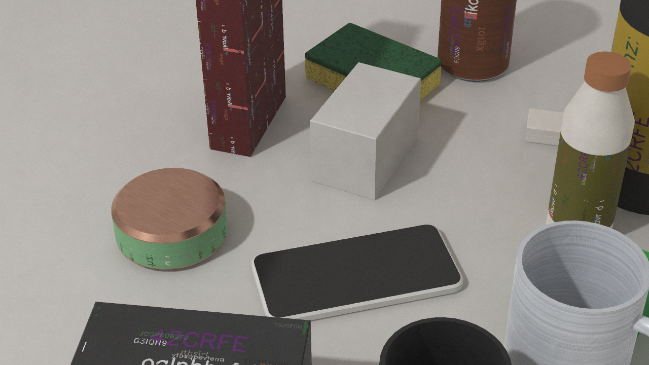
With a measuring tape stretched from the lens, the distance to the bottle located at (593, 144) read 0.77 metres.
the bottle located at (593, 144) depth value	0.77 metres
